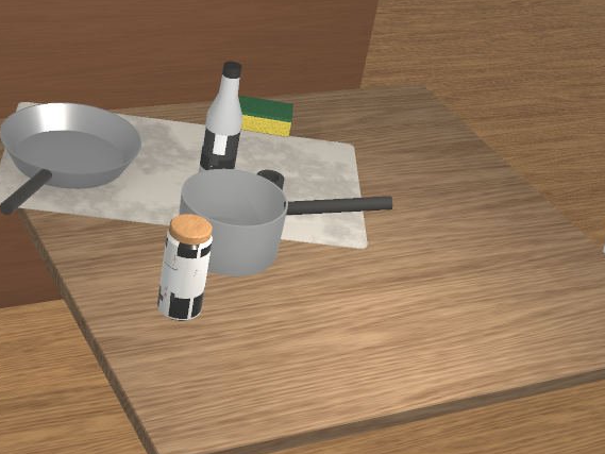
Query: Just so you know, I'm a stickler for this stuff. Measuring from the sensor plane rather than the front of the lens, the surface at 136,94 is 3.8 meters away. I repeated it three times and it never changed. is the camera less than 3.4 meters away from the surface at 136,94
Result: no
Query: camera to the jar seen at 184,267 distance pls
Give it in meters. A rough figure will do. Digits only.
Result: 2.6
